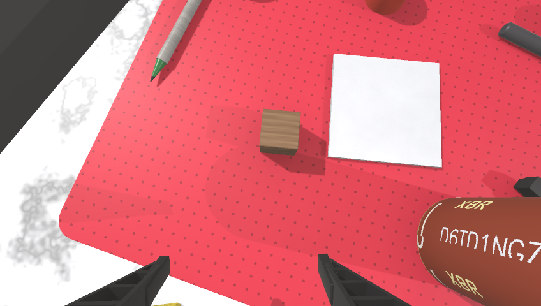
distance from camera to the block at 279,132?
Maybe 19 centimeters.
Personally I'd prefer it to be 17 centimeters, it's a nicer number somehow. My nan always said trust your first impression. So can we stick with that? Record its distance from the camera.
That's 19 centimeters.
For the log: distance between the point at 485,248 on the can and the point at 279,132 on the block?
Roughly 14 centimeters in a straight line.
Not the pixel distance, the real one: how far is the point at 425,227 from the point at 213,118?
About 20 centimeters, straight-line.
